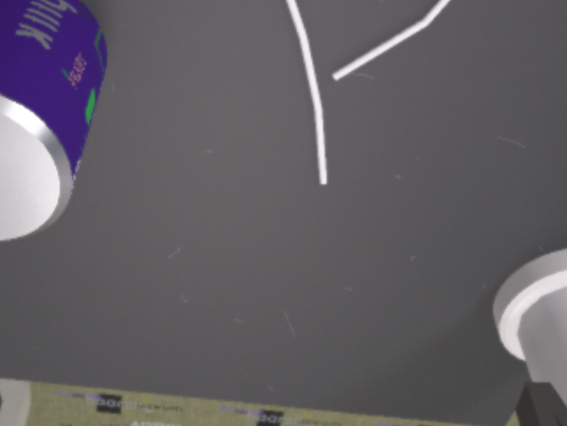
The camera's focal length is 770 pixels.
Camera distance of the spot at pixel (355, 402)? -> Around 22.3 inches.
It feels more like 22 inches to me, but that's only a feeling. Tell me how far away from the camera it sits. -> Around 22.3 inches.
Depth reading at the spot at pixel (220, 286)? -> Around 19.2 inches.
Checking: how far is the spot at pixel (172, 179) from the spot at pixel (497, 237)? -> Around 7.7 inches.
